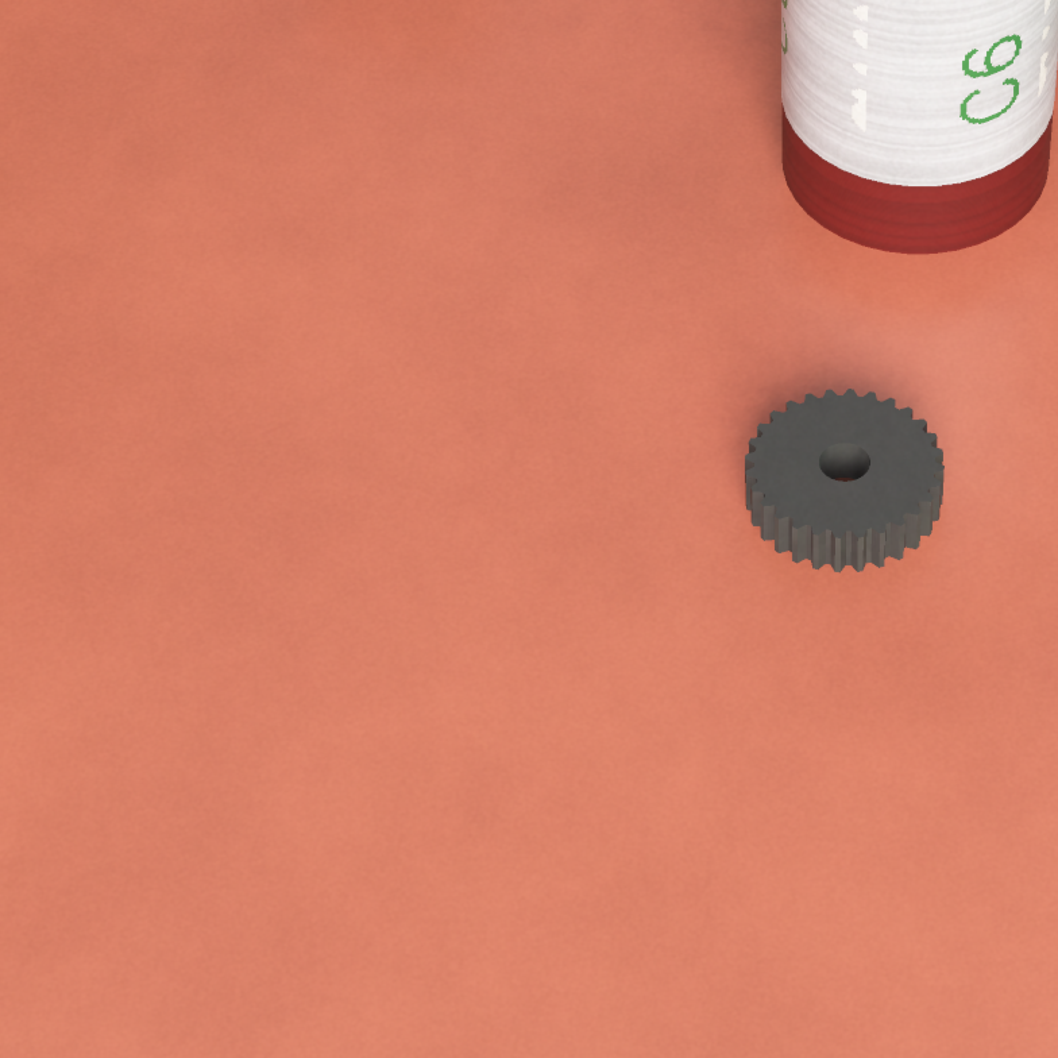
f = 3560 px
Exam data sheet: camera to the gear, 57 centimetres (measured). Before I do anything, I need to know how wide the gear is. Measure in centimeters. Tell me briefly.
The span of the gear from edge to edge is 3.2 centimetres.
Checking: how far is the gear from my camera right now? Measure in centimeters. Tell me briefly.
Relative to the camera, the gear sits at a depth of 57 centimetres.
